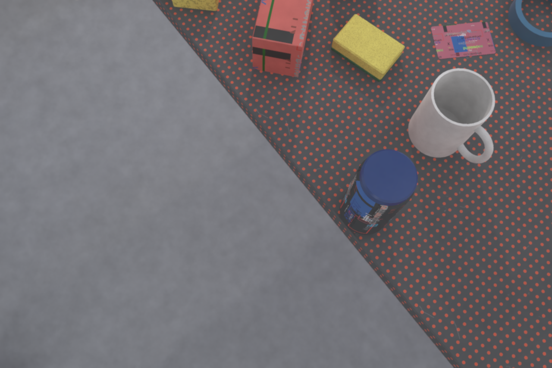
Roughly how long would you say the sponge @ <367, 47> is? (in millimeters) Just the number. 88
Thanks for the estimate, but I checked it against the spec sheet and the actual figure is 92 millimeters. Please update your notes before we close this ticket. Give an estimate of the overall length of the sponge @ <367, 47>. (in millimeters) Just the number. 92
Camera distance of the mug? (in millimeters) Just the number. 769
